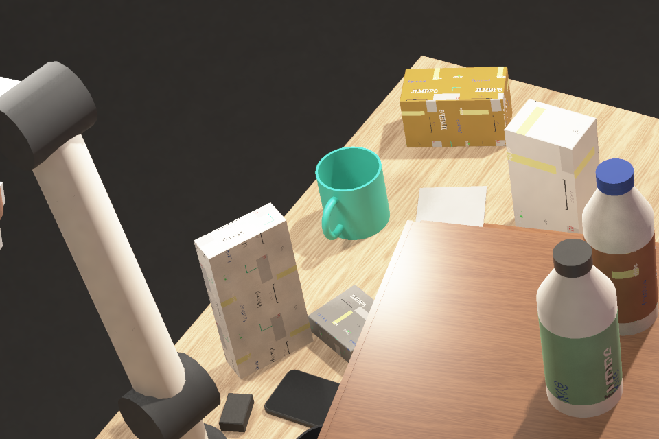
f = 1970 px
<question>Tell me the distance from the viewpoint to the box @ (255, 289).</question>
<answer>228 cm</answer>
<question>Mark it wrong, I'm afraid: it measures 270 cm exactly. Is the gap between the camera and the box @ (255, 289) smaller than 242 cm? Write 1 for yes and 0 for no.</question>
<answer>0</answer>
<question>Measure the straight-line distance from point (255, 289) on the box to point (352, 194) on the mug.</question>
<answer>27 cm</answer>
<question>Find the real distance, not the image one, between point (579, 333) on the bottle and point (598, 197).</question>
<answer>14 cm</answer>
